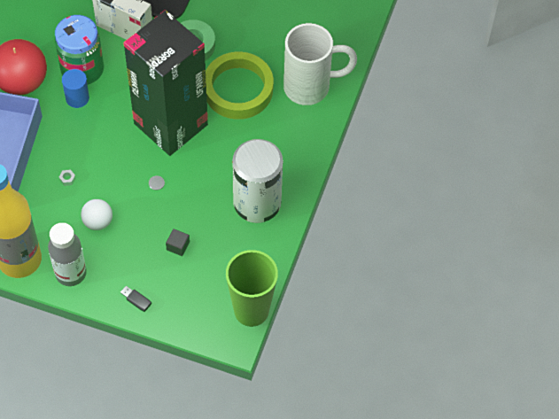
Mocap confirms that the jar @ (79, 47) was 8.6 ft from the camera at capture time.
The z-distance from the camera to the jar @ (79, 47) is 8.6 ft.
